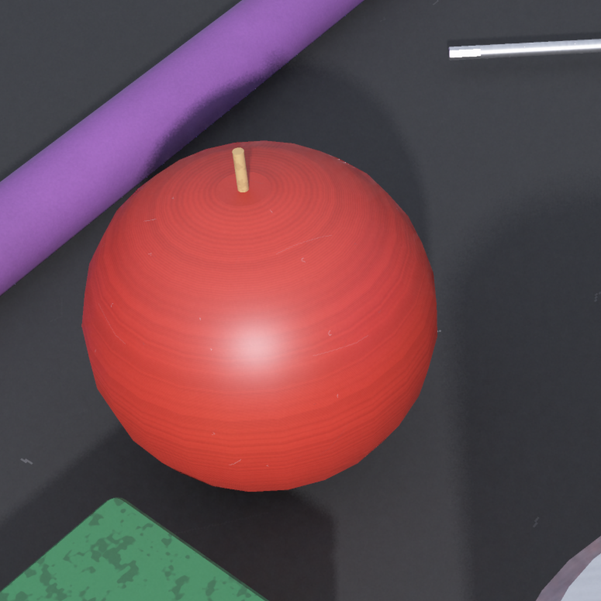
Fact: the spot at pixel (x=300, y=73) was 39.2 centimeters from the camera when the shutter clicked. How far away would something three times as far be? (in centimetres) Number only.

117.6

